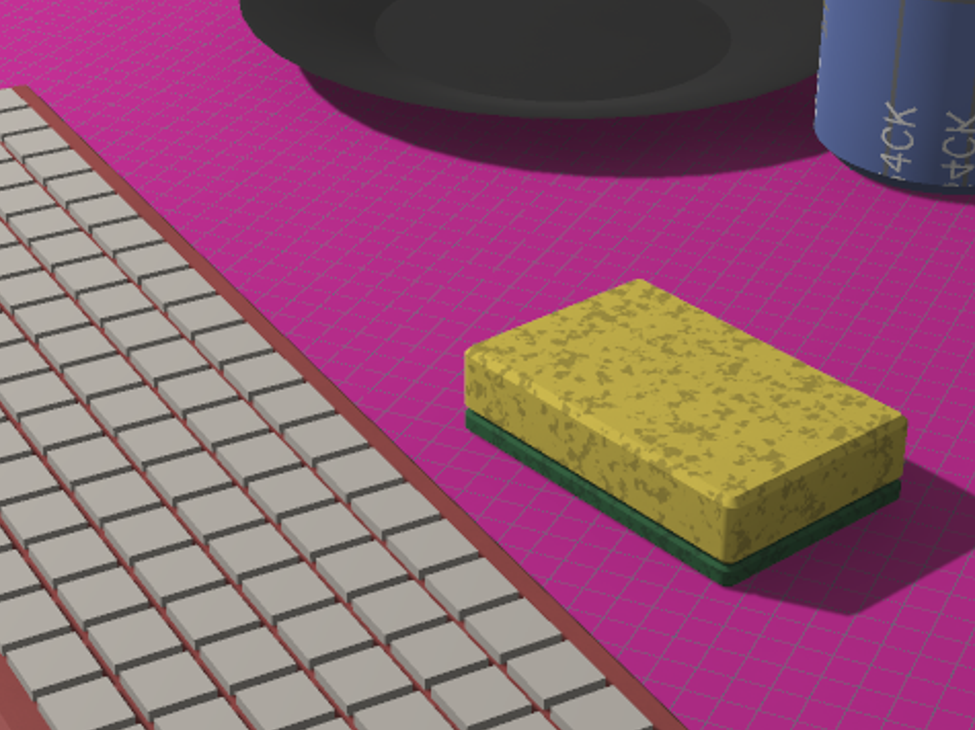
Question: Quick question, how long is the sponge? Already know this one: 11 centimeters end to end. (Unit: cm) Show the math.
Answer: True size = 11.0 cm (your figure)
Answer: 11.0 cm
